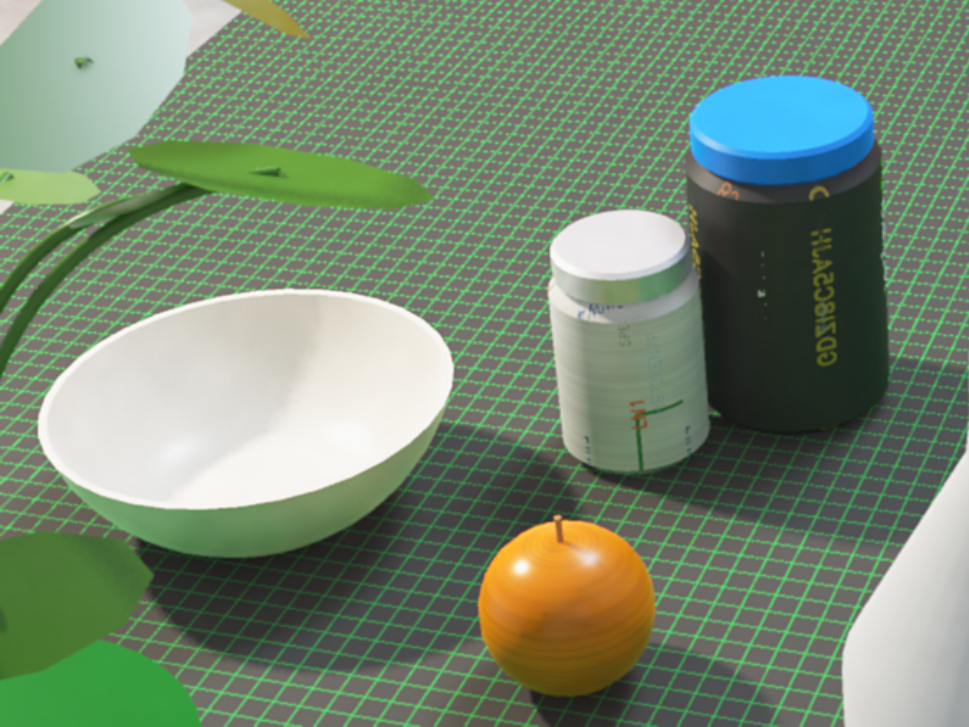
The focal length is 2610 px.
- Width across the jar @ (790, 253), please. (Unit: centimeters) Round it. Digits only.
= 8
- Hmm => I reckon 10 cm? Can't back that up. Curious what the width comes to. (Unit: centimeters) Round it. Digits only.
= 8
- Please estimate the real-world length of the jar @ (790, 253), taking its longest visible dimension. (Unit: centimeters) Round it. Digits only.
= 15
